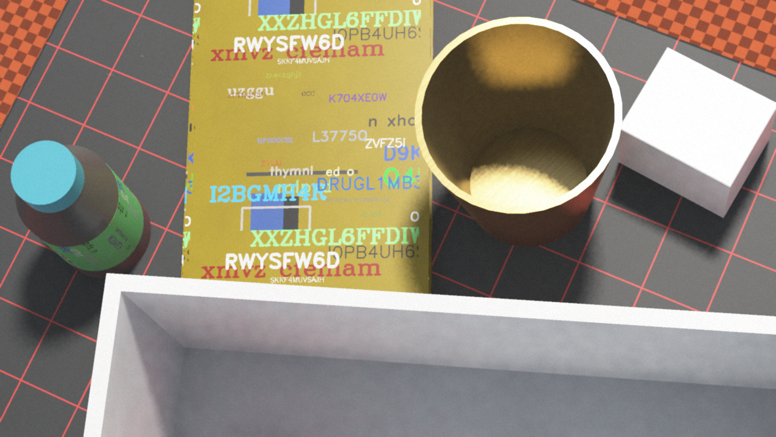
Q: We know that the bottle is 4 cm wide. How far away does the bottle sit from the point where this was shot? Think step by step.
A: Real size ≈ 4.0 cm (as stated)
Opposite edges: (46, 244), (111, 169)
Size in pixels = √((111 - 46)² + (244 - 169)²) = 99 px
Focal length ≈ 1770 px
Depth = focal length · real size / size in pixels = 1770 · 4.0 / 99 = 71.5 cm
